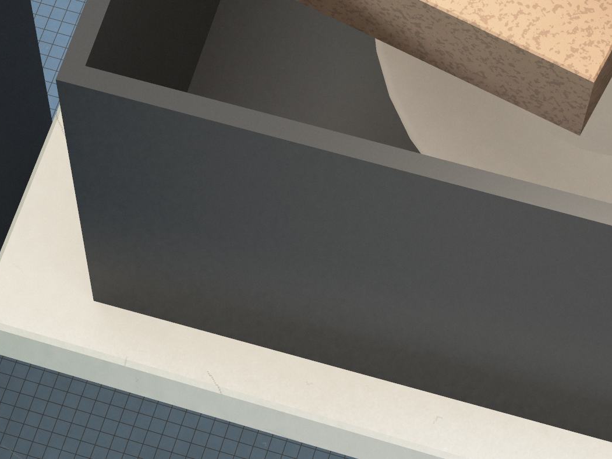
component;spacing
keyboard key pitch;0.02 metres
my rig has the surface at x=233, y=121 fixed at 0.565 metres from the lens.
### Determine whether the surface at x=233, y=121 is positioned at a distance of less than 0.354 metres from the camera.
no

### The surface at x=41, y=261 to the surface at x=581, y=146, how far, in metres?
I get 0.161 metres.

